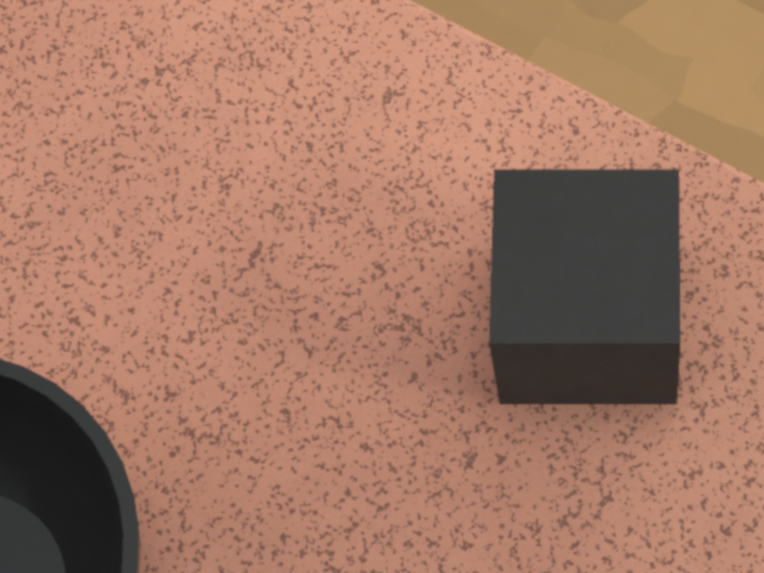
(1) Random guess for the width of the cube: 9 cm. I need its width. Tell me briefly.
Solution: Edge to edge, the cube spans 4 cm.
